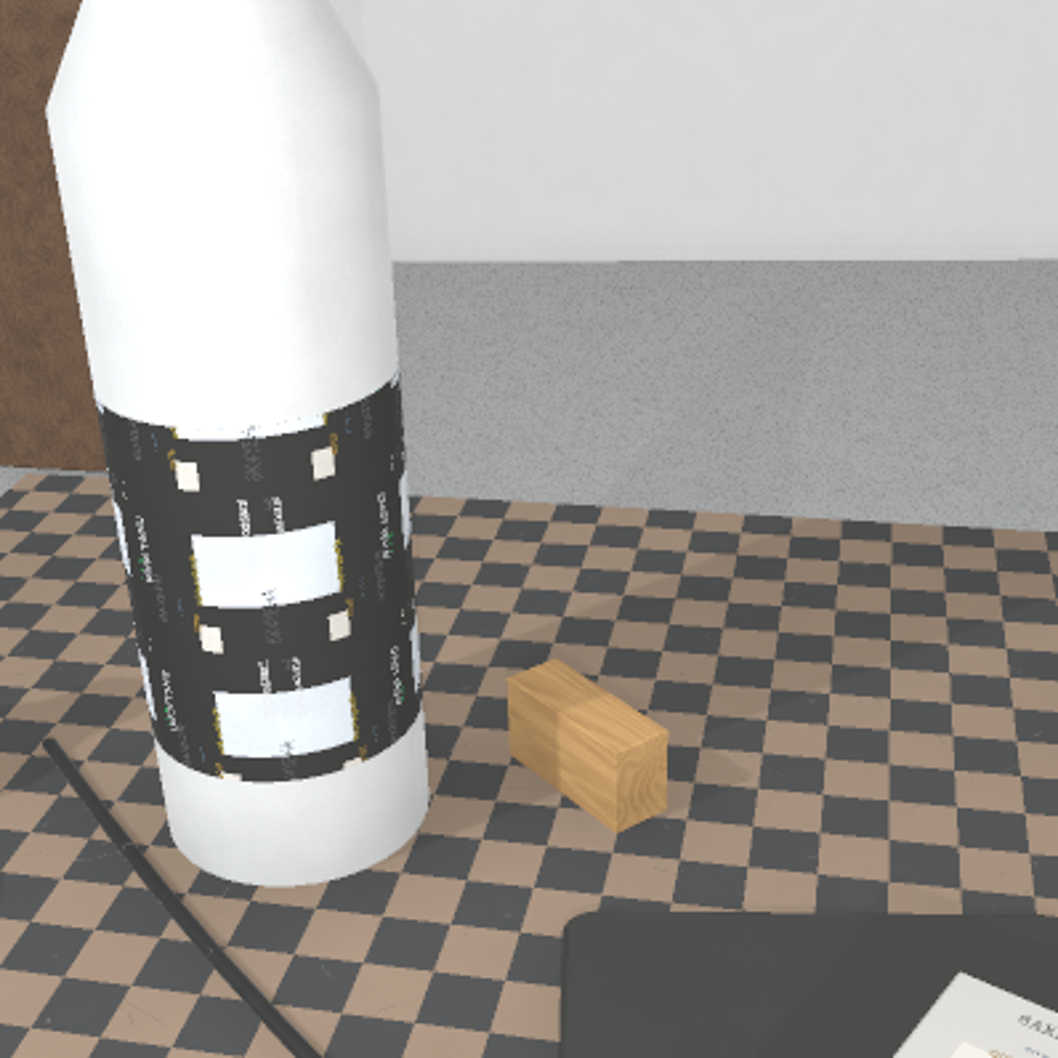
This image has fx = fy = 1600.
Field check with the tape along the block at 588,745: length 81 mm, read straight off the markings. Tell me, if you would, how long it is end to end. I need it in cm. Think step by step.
Real size ≈ 8.1 cm (from the question)
So the length is 8.1 cm.
